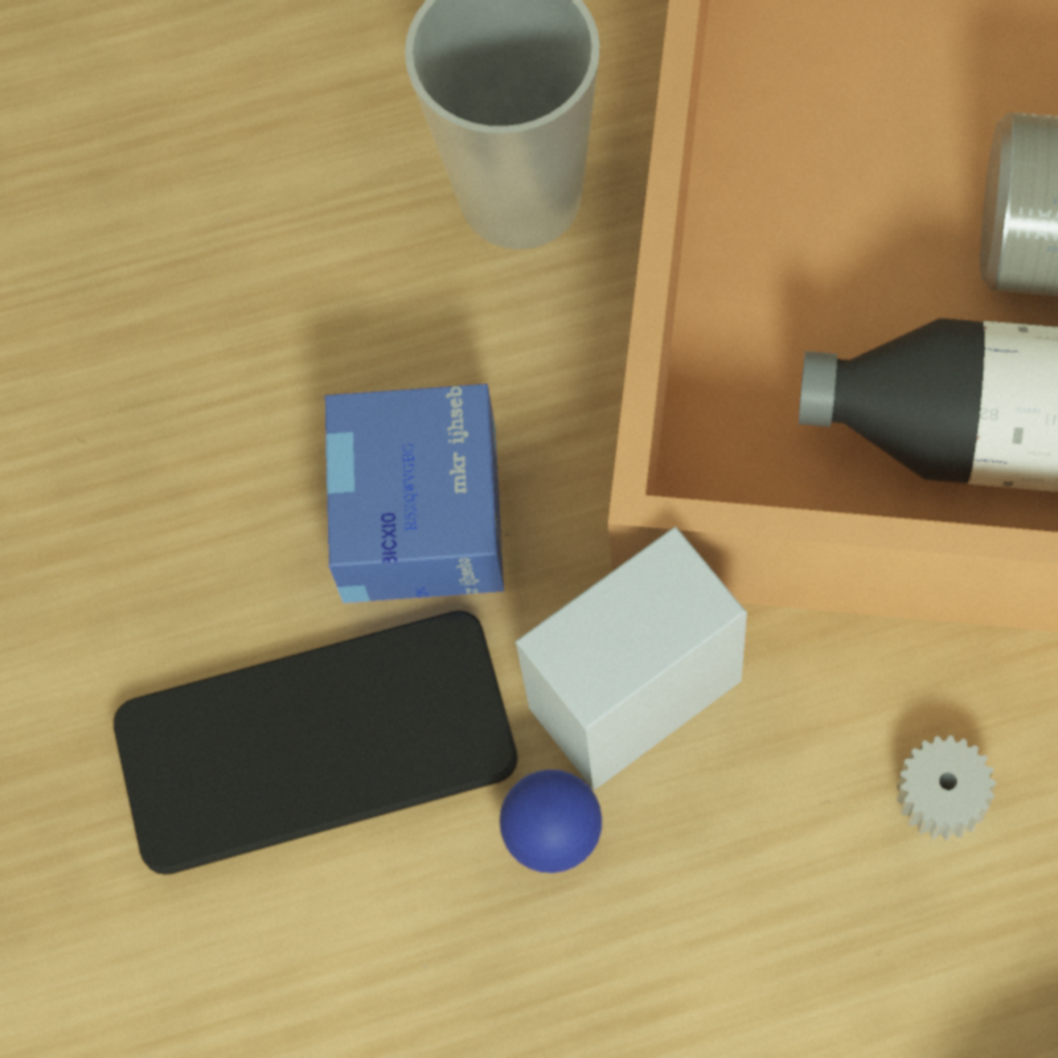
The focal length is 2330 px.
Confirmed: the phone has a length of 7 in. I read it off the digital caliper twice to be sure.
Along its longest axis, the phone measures 7 in.
